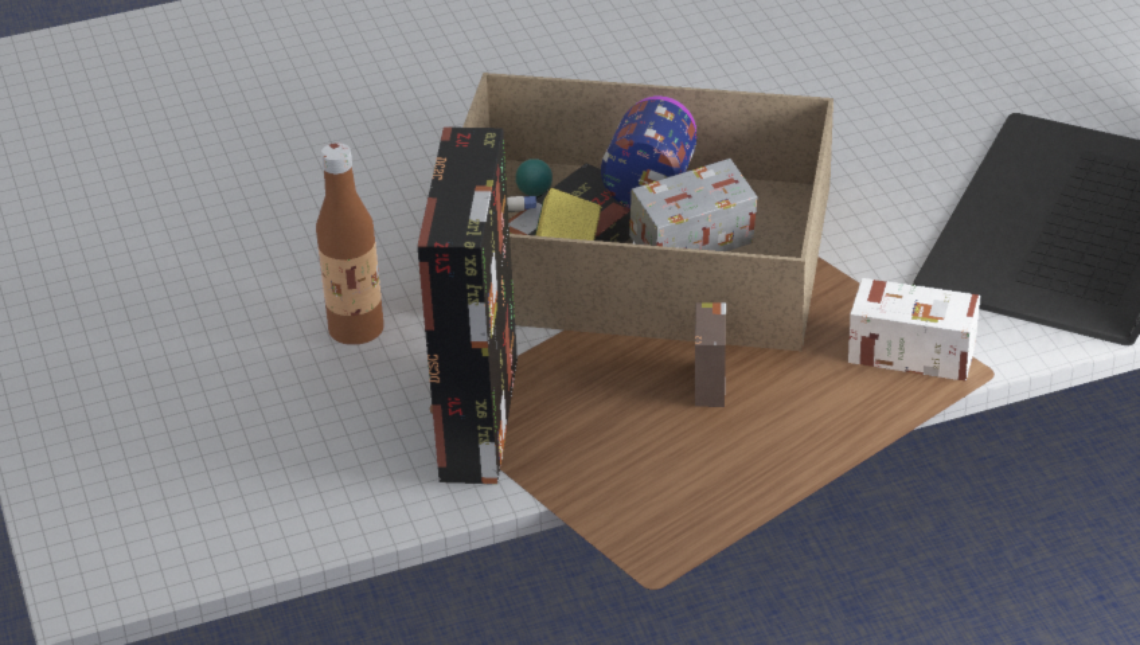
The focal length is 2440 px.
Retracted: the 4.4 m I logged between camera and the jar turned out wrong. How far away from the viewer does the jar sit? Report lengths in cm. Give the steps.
Real span ~ 8.4 cm
Edges: (615, 135), (685, 170)
Span in the image = sqrt((685 - 615)**2 + (170 - 135)**2) = 78 px
Depth = focal length * real span / span in the image = 2440 * 8.4 / 78 = 262.8 cm
